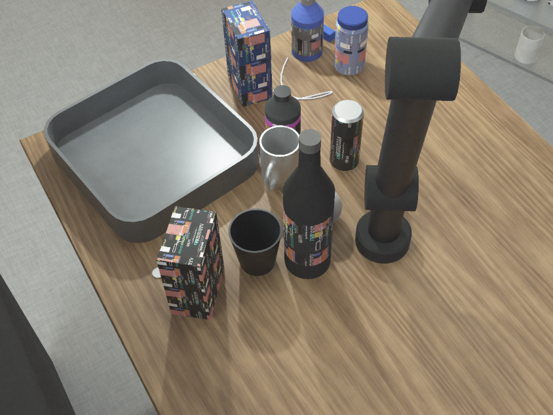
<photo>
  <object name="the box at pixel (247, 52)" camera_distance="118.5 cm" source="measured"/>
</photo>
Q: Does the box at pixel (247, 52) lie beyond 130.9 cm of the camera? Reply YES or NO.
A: NO
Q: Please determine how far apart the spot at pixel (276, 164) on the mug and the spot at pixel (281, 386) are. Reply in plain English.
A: 32.4 cm
